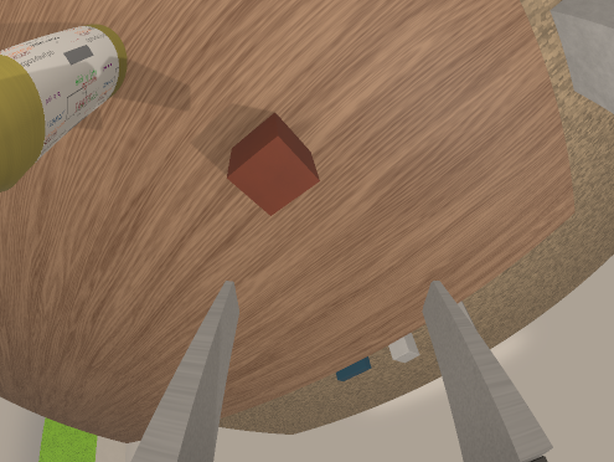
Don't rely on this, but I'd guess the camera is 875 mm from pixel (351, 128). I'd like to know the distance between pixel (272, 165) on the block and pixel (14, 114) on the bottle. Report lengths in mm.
149 mm
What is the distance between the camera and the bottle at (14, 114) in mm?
70 mm
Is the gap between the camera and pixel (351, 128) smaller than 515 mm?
yes
